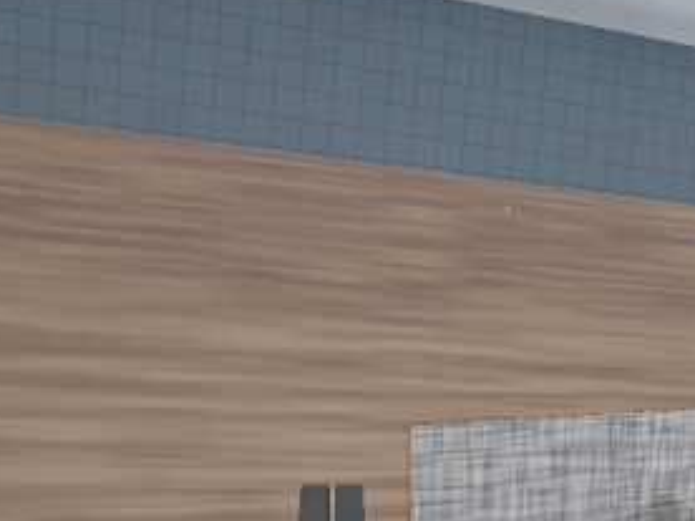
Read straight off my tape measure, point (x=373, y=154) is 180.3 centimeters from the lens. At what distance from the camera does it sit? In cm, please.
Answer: The z-distance from the camera to point (x=373, y=154) is 180.3 centimeters.
